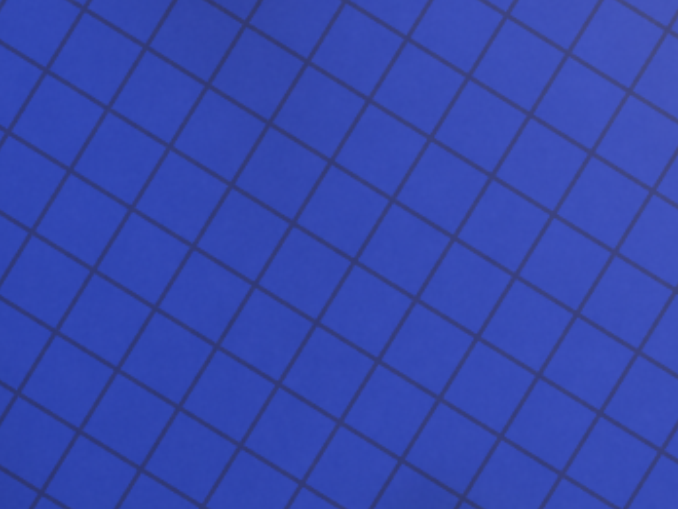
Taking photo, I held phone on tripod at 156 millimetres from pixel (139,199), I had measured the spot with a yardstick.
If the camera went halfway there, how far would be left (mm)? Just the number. 78
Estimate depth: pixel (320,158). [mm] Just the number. 154
